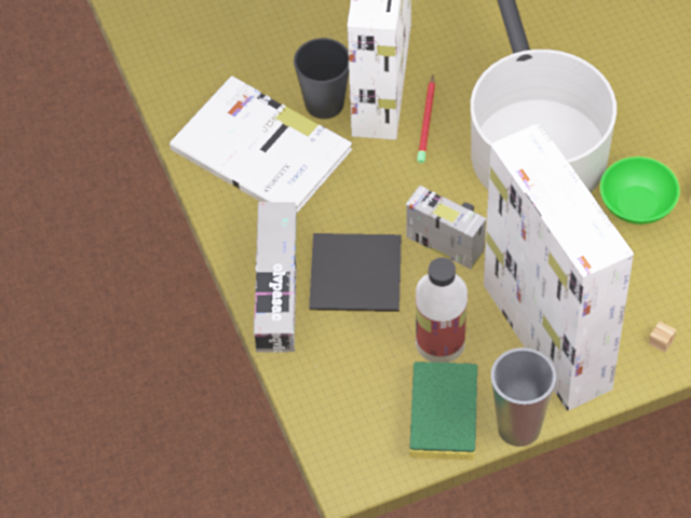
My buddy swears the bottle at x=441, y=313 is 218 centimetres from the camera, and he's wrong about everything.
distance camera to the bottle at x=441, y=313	240 centimetres
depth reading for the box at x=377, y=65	255 centimetres
